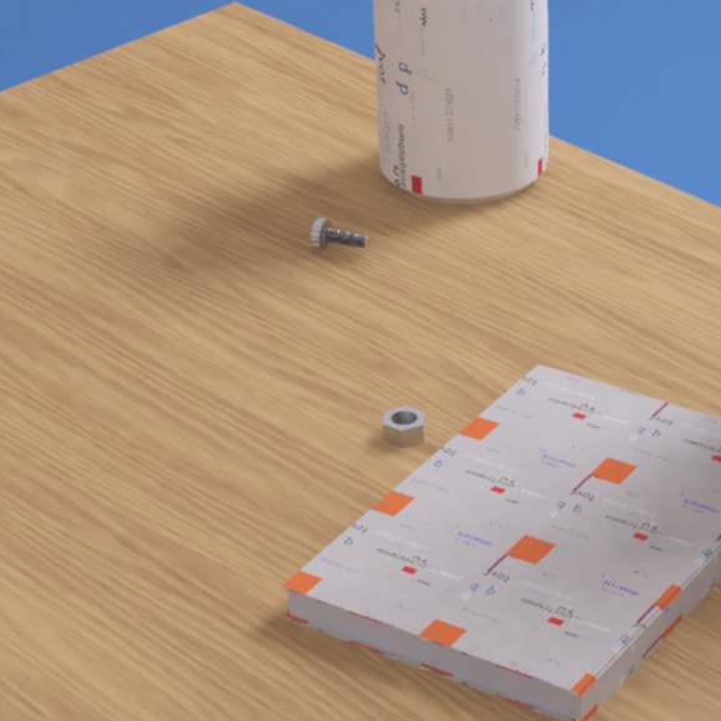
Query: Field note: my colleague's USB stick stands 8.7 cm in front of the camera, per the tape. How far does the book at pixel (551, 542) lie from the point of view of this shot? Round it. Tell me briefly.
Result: About 105 cm.
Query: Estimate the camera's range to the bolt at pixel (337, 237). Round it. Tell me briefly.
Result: It's 127 cm away.
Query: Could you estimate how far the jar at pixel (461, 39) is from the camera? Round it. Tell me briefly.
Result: Estimated at 126 cm.
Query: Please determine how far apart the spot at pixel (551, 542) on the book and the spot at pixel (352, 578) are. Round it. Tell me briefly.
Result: Looks like 7 cm.
